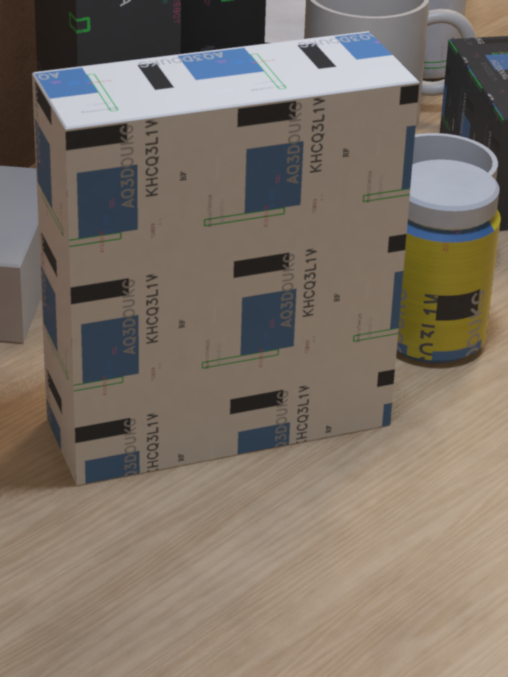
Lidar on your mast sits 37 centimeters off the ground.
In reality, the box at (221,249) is 18.4 centimeters wide.
